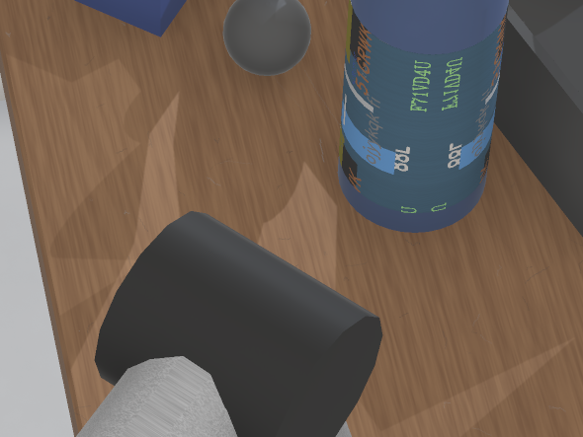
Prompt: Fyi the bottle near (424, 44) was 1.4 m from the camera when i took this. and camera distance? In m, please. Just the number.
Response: 1.4

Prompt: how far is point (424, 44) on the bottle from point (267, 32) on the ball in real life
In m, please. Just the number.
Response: 0.14

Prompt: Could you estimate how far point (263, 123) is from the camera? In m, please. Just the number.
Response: 1.54

